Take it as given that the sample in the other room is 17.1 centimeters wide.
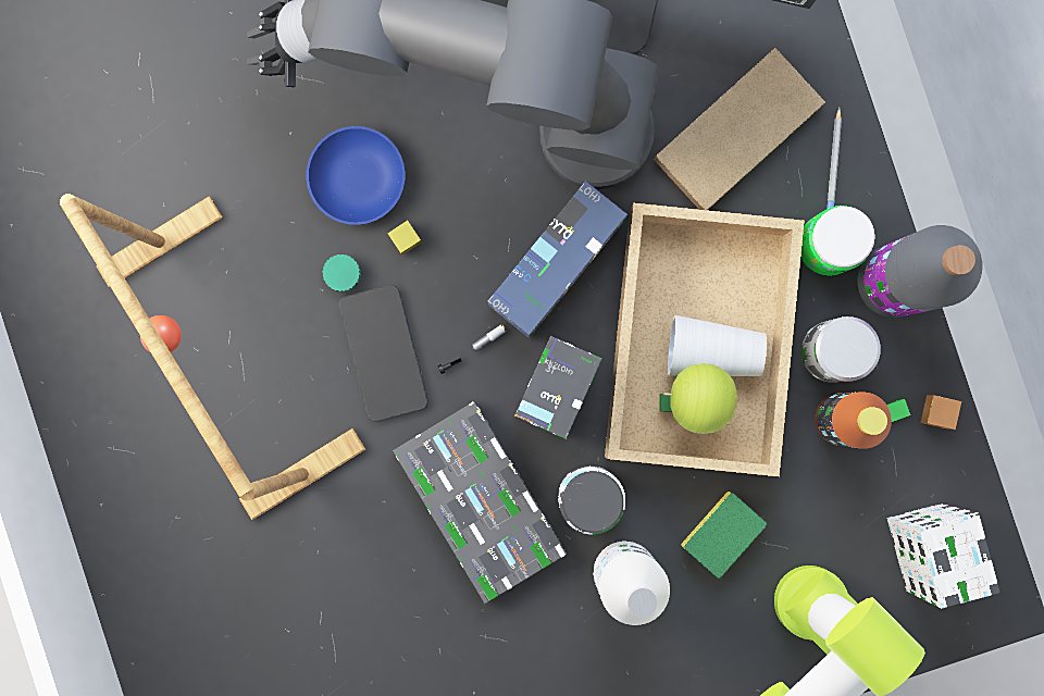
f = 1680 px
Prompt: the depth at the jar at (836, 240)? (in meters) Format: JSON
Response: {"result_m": 1.93}

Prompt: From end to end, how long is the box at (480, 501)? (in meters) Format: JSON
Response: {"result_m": 0.21}

